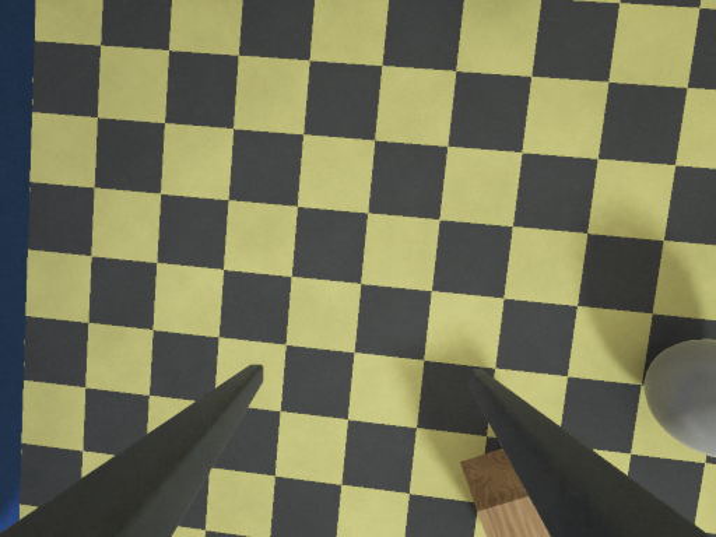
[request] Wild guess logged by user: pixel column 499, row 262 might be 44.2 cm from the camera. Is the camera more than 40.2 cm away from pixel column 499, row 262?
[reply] no
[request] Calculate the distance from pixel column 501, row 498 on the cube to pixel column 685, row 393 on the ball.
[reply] 11.7 cm
